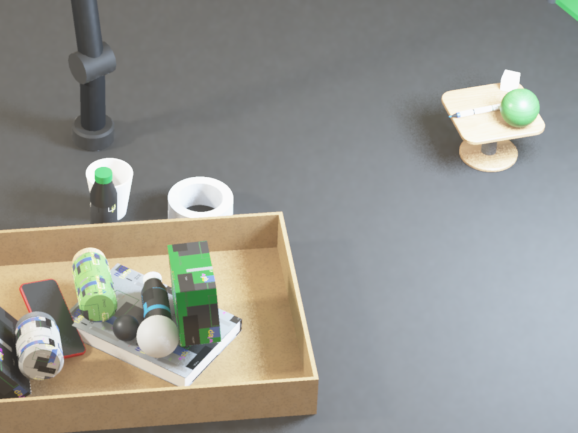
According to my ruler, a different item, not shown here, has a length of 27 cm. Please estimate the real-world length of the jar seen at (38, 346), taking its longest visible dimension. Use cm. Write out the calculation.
Depth ≈ 408.1 cm
Endpoints: (32, 312), (44, 379)
Apparent span = √((44 - 32)² + (379 - 312)²) = 68 px
Focal length ≈ 2630 px
True span = depth · apparent span / focal length = 408.1 · 68 / 2630 = 10.6 cm
